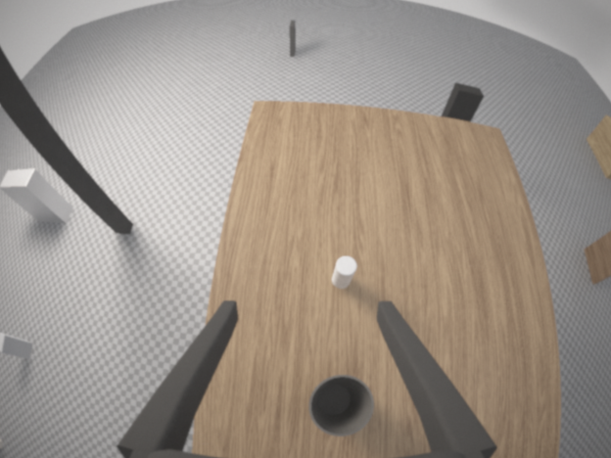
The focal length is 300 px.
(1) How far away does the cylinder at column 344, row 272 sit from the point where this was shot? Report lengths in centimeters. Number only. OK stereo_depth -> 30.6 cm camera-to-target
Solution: 30.6
